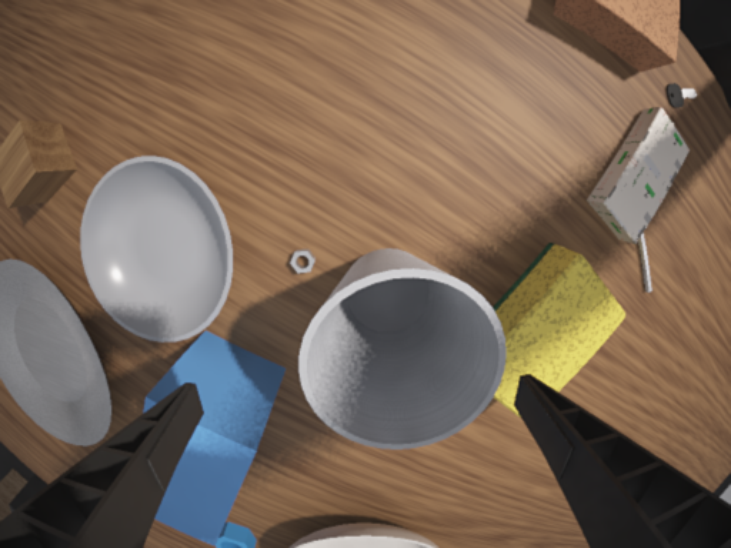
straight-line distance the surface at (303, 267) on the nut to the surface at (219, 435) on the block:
10.8 centimeters.
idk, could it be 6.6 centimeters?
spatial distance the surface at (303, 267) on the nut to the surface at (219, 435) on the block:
10.8 centimeters.
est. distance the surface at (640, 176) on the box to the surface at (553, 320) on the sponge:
11.6 centimeters.
